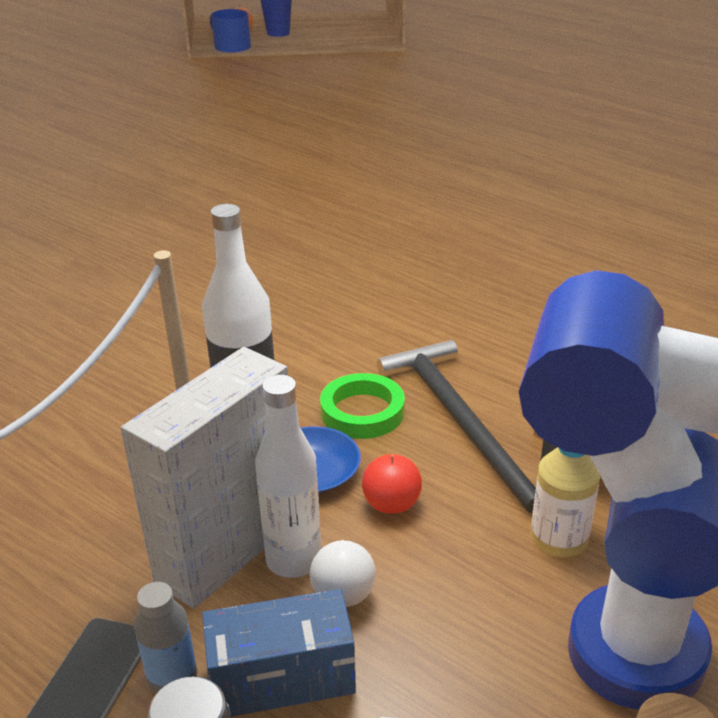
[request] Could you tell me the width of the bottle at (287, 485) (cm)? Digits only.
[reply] 5.7
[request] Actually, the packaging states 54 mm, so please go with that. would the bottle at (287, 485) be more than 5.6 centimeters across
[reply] no
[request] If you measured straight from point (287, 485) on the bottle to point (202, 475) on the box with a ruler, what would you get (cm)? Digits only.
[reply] 7.8
